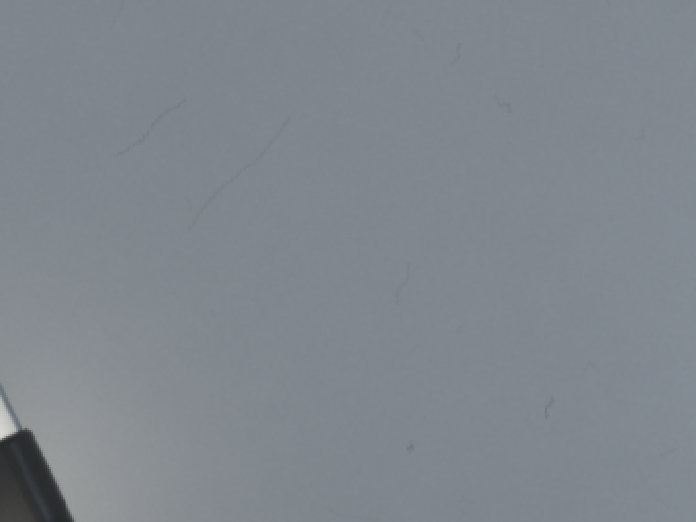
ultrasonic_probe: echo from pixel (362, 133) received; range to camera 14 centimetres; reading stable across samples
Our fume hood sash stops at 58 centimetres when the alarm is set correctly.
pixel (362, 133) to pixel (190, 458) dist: 4 centimetres
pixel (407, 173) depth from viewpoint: 14 centimetres
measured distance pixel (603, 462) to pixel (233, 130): 5 centimetres
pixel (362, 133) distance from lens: 14 centimetres
